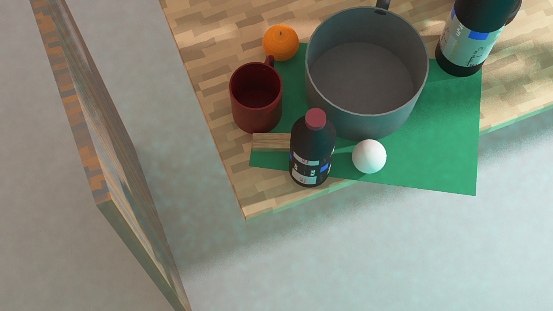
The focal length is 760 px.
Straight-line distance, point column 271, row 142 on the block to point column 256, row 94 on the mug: 0.1 meters.
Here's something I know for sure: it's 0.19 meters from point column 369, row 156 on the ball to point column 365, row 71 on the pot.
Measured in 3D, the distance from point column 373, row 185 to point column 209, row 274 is 0.52 meters.
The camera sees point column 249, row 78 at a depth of 1.3 meters.
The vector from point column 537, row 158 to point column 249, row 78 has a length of 1.18 meters.
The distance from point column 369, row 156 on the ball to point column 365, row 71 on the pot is 0.19 meters.
